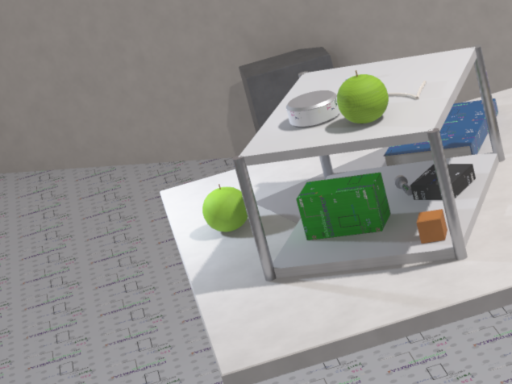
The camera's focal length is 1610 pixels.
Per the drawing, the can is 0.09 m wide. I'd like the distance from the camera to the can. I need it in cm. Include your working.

True size = 9.0 cm (as stated)
Edge pixels: (287, 115), (336, 103)
Apparent size = √((336 − 287)² + (115 − 103)²) = 50 px
Distance from the camera = focal length × true size / apparent size = 1610 × 9.0 / 50 = 289.8 cm
